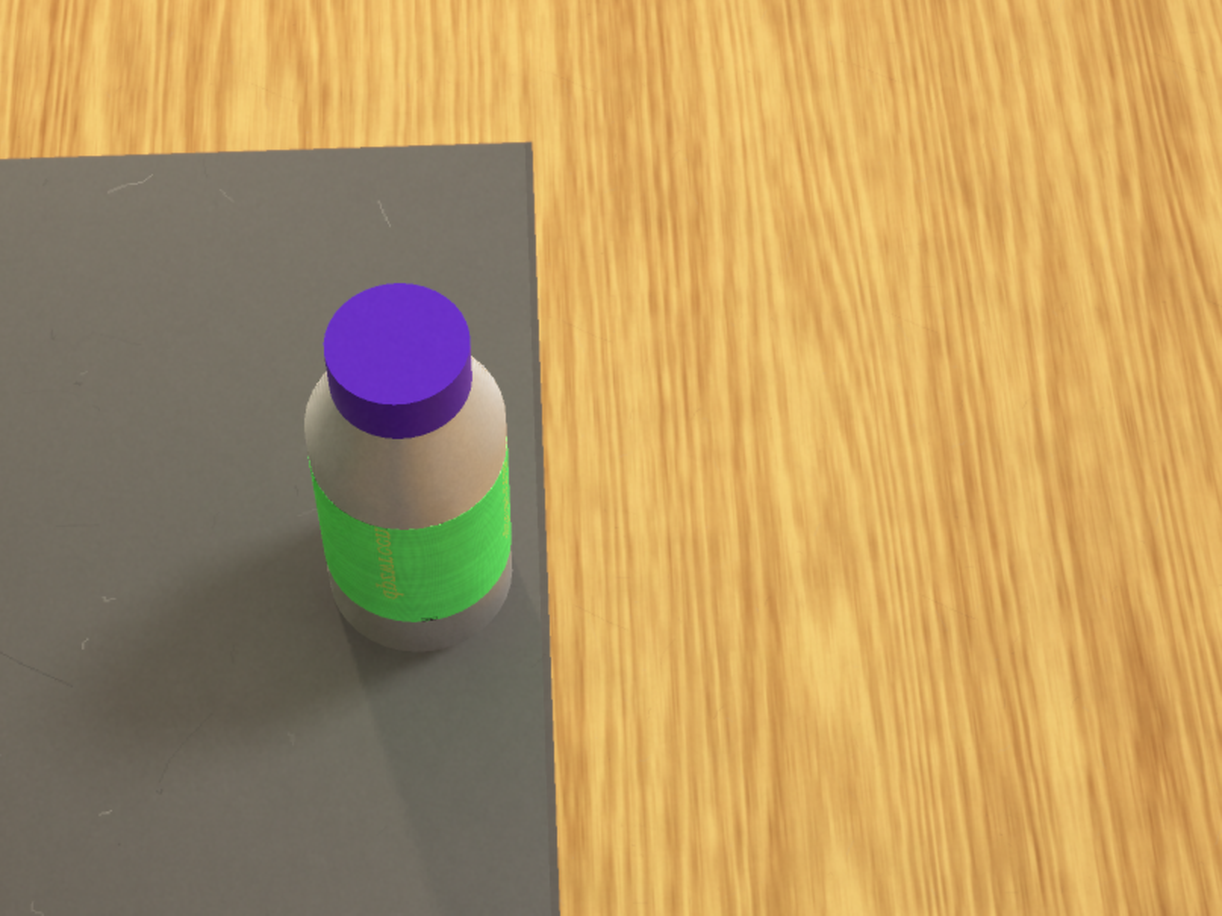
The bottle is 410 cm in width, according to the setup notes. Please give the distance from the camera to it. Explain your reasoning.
410 cm can't be right, so I'll go by the picture.
Actual size ≈ 4.2 cm
Edges: (310, 474), (508, 460)
Size in pixels = √((508 - 310)² + (474 - 460)²) = 198 px
Focal length ≈ 2480 px
Distance = focal length · actual size / size in pixels = 2480 · 4.2 / 198 = 52.6 cm
